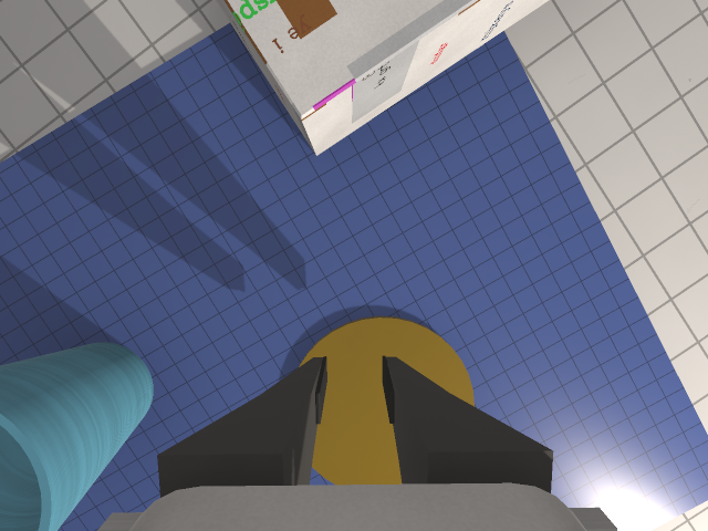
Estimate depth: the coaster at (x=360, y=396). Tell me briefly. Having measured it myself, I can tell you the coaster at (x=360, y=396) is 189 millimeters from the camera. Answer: From what you told me, 189 millimeters.
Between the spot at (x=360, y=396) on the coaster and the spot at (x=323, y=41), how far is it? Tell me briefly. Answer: 158 millimeters
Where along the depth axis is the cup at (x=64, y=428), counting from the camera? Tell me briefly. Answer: The camera is 124 millimeters from the cup at (x=64, y=428).
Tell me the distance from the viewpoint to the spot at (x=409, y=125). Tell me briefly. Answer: 180 millimeters from the camera.
